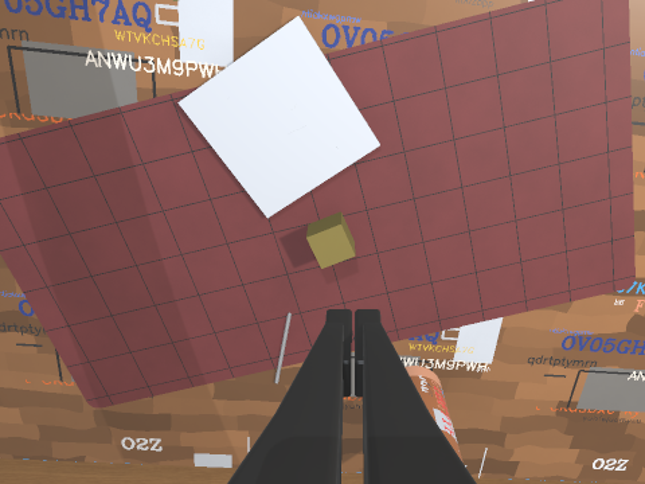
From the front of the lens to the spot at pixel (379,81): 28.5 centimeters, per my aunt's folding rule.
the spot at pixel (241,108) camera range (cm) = 29
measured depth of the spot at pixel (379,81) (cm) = 28.5
